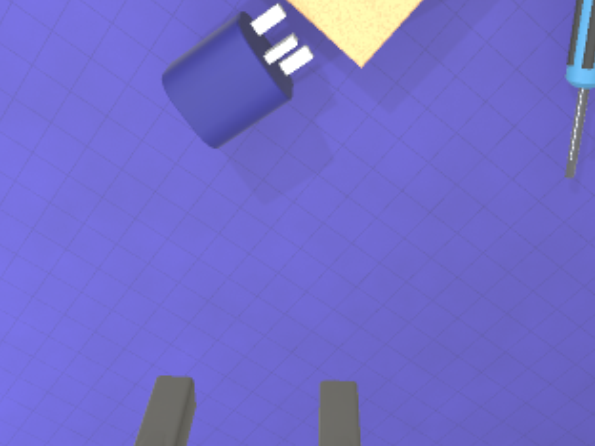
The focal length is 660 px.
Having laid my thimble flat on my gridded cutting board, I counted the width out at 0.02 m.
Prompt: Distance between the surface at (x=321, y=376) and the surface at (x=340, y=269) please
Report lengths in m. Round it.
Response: About 0.08 m

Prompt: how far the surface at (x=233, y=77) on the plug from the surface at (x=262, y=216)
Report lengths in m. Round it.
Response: About 0.1 m

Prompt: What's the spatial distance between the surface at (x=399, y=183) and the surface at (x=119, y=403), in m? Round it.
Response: About 0.23 m

